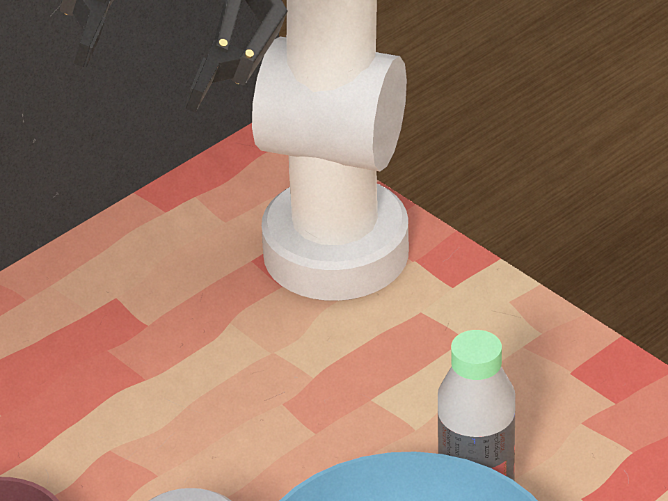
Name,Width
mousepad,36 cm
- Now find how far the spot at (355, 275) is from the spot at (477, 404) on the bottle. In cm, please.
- Going straight from the spot at (477, 404) on the bottle to the spot at (355, 275) covers 23 cm.
